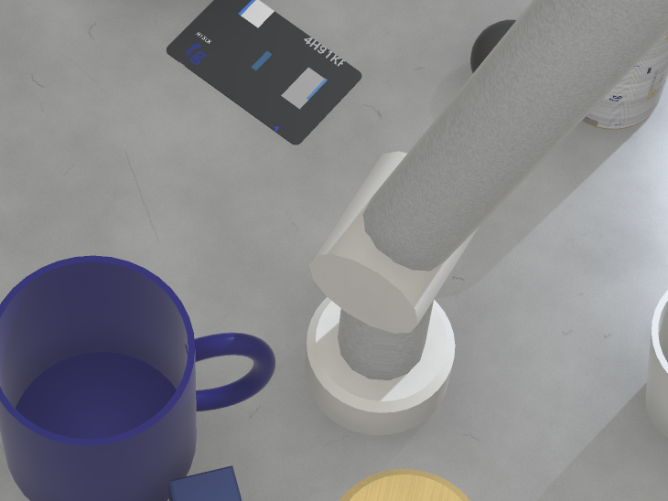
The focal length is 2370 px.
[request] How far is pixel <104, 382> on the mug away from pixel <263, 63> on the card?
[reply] About 19.1 centimeters.
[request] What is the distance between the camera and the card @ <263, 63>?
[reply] I'd estimate 119 centimeters.
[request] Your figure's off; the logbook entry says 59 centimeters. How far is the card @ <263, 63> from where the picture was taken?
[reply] From what you told me, 59 centimeters.
